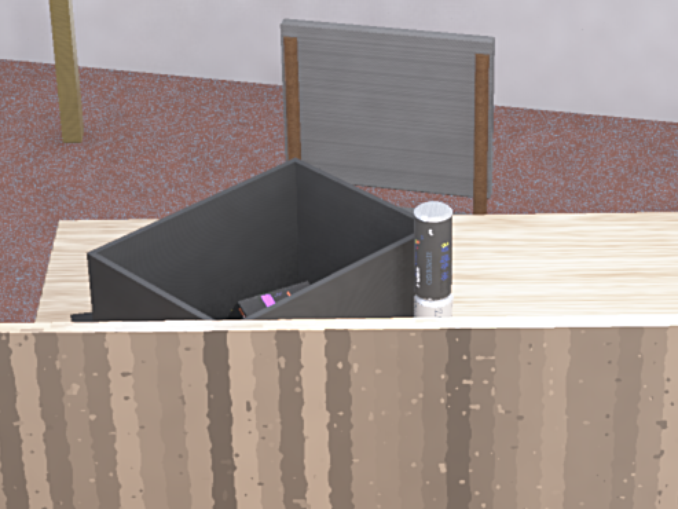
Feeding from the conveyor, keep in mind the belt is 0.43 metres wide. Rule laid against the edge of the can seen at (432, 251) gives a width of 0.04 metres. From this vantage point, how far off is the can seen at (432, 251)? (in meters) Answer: 2.38
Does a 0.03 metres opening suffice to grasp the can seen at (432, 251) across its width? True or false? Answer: False
